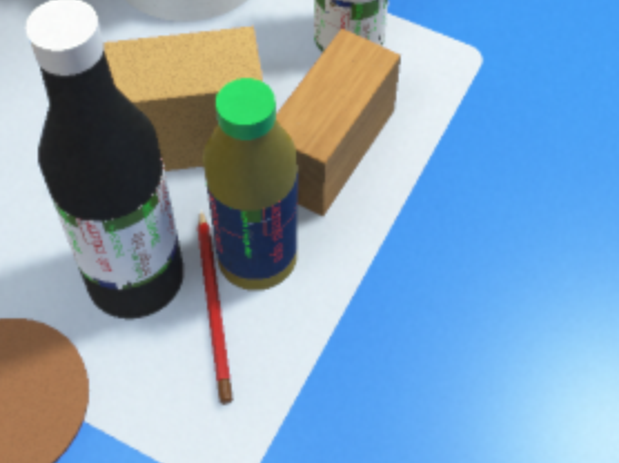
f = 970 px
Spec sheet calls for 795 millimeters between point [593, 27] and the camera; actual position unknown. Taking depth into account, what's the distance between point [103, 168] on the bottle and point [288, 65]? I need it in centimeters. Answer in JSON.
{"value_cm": 26.1}
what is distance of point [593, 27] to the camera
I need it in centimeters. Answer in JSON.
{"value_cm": 72.7}
